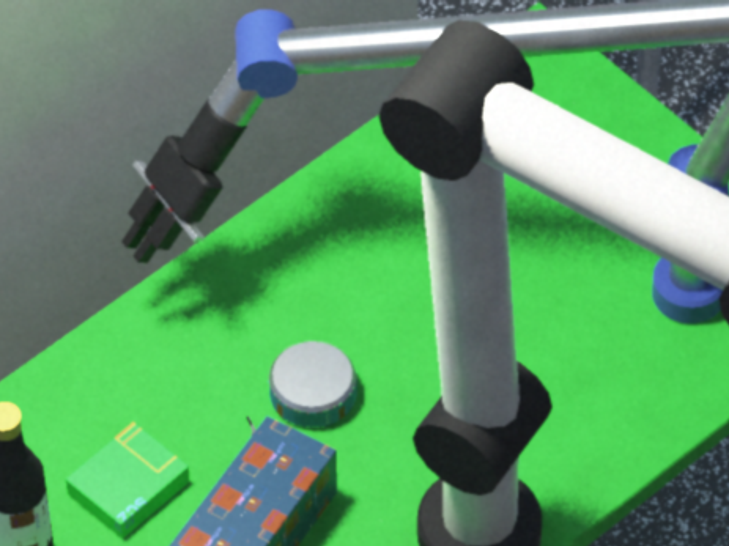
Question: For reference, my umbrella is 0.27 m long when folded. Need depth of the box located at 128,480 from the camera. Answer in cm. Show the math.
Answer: Physical size ≈ 9.6 cm
Edges: (89, 512), (165, 448)
Size in pixels = √((165 - 89)² + (512 - 448)²) = 99 px
Focal length ≈ 4010 px
Distance = focal length · physical size / size in pixels = 4010 · 9.6 / 99 = 388.8 cm
